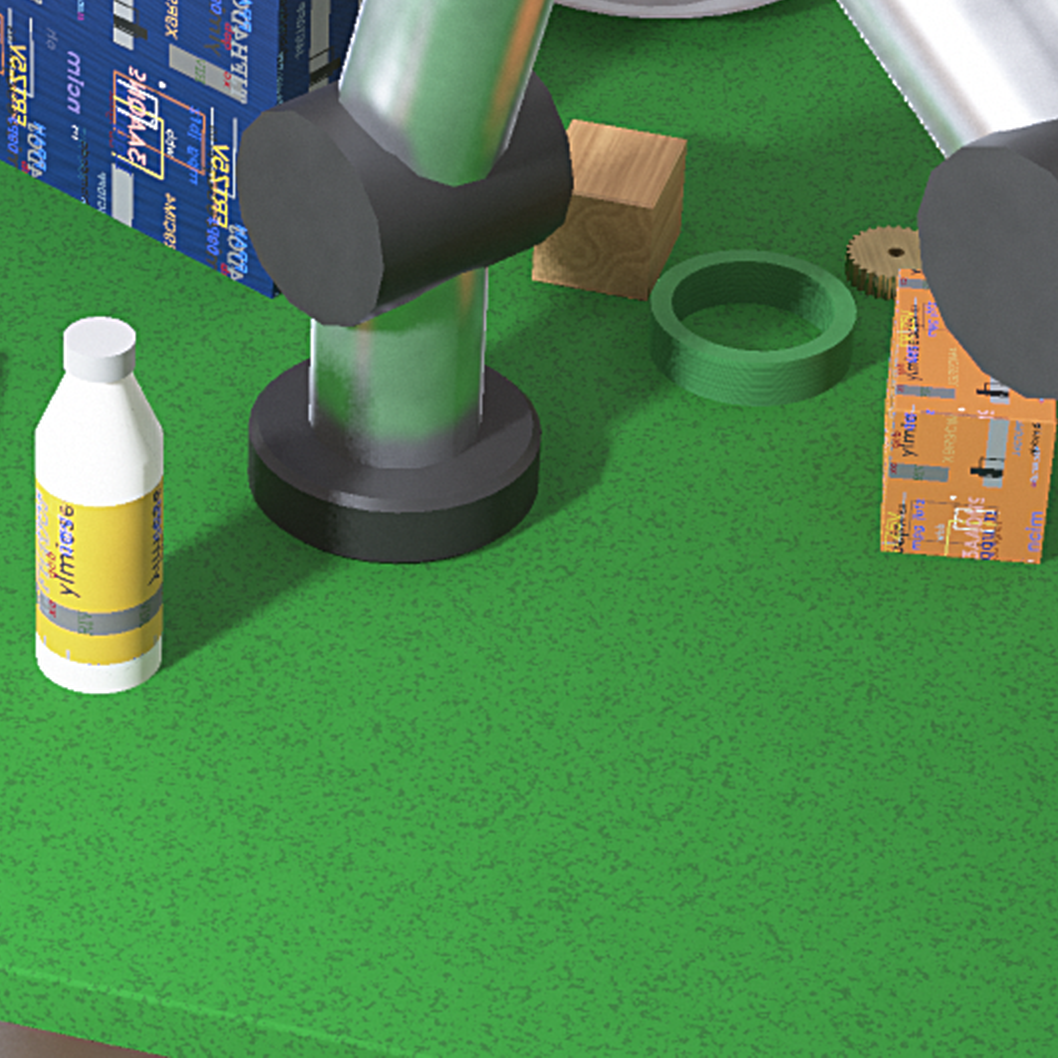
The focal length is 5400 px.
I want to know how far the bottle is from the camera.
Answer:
approx. 2.26 m
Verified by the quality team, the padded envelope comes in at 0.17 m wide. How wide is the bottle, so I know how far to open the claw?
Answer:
approx. 0.05 m
